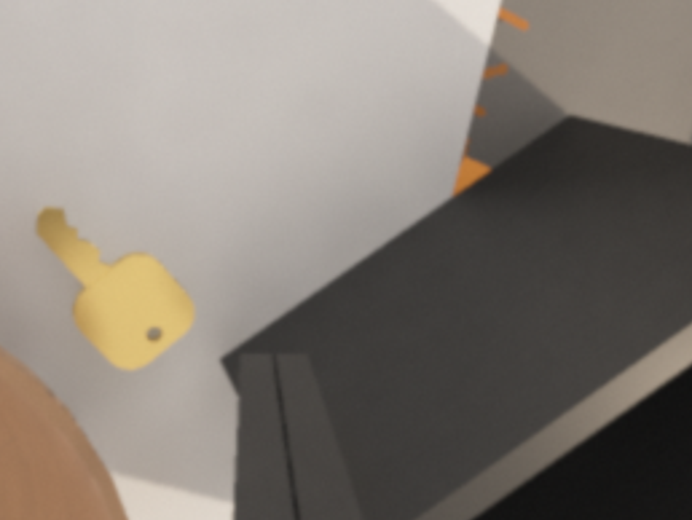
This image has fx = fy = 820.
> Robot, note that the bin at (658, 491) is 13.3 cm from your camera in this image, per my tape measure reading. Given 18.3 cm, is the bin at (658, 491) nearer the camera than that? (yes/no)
yes
